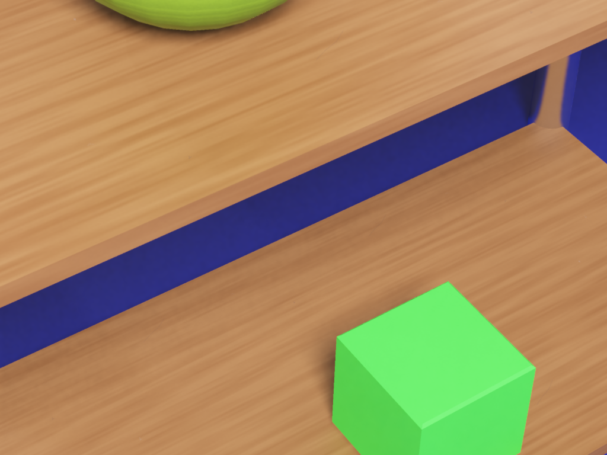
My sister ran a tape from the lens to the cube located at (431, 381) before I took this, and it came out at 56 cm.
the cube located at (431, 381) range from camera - 56 cm
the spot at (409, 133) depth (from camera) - 73.4 cm
